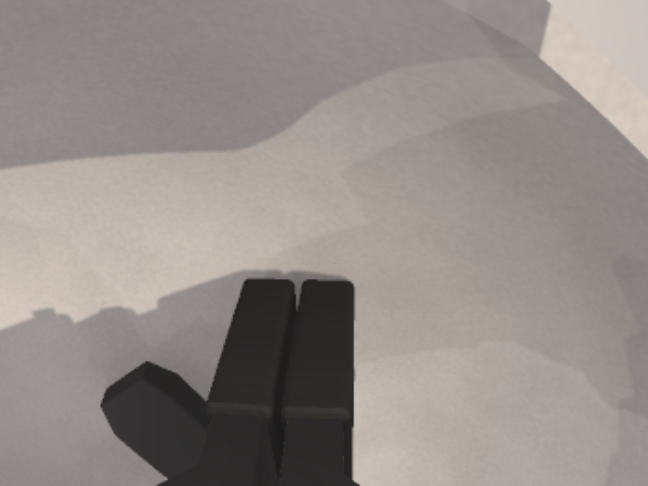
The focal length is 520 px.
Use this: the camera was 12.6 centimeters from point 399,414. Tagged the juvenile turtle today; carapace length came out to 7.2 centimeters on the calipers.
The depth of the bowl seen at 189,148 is 8 centimeters.
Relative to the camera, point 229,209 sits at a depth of 9.5 centimeters.
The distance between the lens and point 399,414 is 12.6 centimeters.
